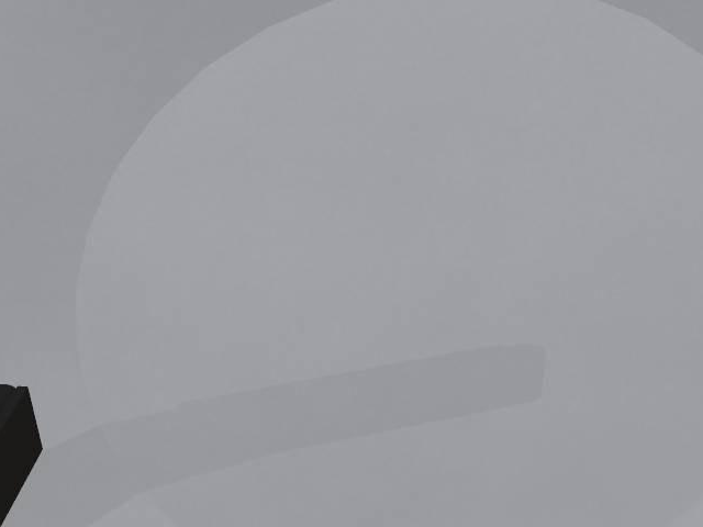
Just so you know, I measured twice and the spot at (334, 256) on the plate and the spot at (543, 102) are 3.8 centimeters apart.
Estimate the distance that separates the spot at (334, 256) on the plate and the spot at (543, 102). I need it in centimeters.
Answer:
3.8 centimeters
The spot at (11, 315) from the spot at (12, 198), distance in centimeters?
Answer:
2 centimeters
